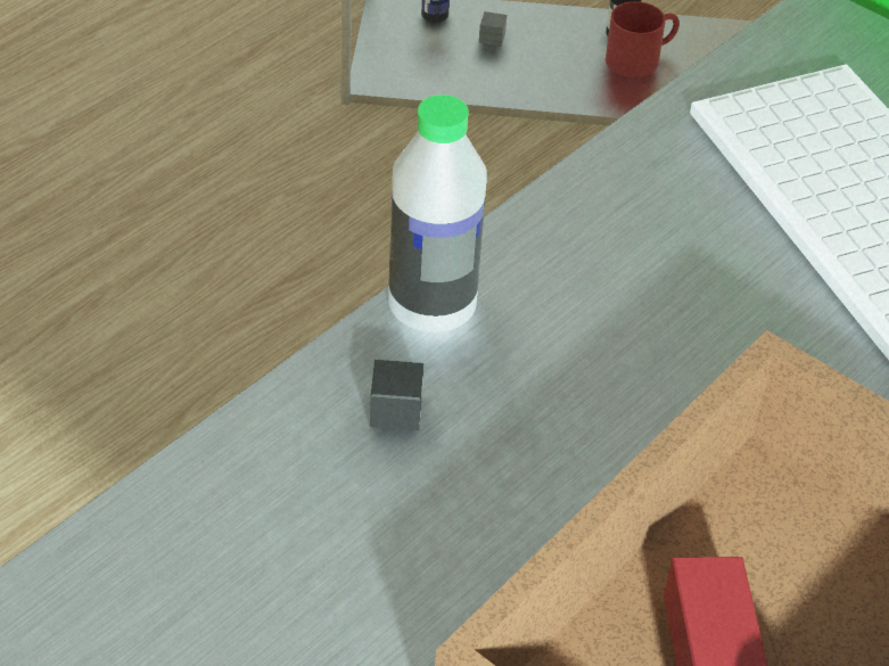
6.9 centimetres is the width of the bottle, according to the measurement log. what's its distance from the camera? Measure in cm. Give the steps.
Physical size = 6.9 cm (given)
Opposite edges: (391, 210), (482, 216)
Size in pixels = sqrt((482 - 391)**2 + (216 - 210)**2) = 91 px
Focal length ~ 1770 px
Depth = focal length * physical size / size in pixels = 1770 * 6.9 / 91 = 134.2 cm
